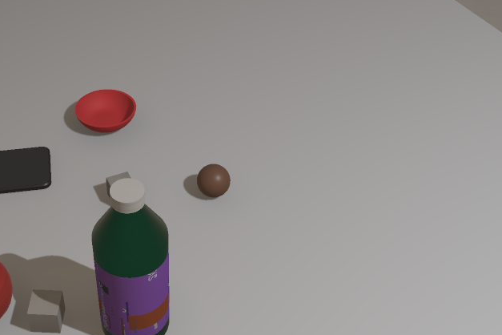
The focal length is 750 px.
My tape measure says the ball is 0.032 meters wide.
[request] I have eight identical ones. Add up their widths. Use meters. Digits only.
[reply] 0.256
